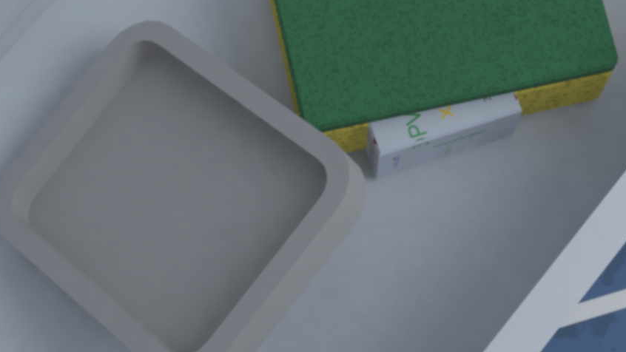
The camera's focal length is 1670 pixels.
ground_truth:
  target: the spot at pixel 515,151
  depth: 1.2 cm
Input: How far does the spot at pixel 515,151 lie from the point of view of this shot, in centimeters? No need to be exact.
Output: I think there's been a mix-up: it looks like 52 cm, not 1.2 cm.
